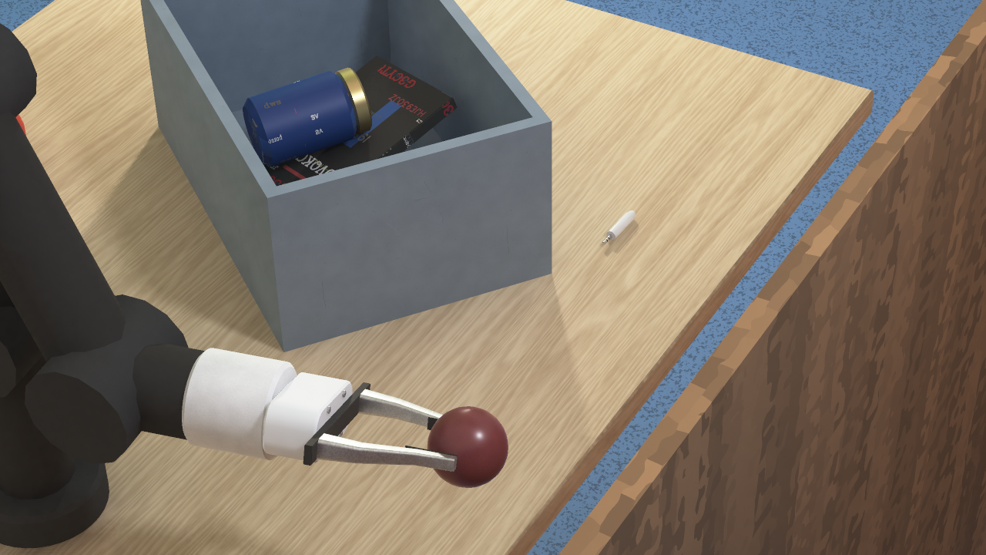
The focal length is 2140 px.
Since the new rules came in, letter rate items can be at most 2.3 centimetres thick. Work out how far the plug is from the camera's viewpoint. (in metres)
~2 m

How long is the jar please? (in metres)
~0.11 m

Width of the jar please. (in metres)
~0.07 m

